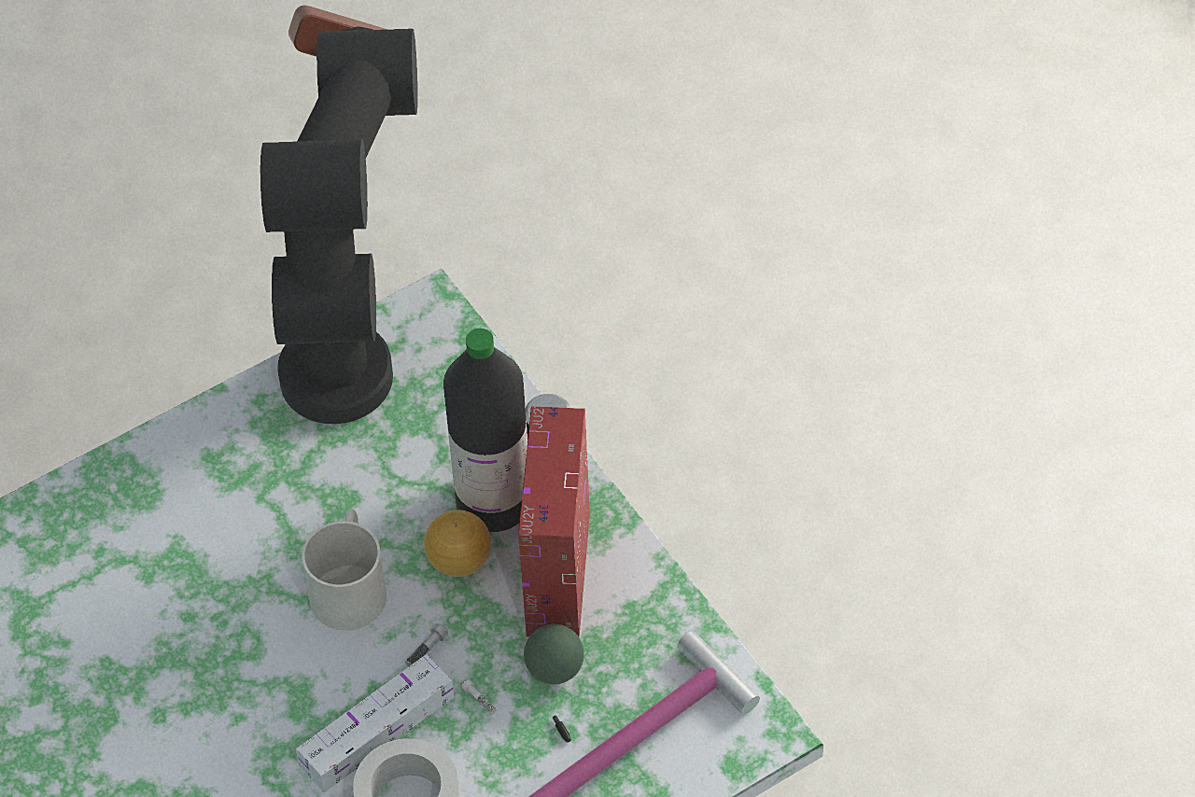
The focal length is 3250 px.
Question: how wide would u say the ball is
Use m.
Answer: 0.07 m

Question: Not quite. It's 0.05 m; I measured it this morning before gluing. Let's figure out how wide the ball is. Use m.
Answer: 0.05 m

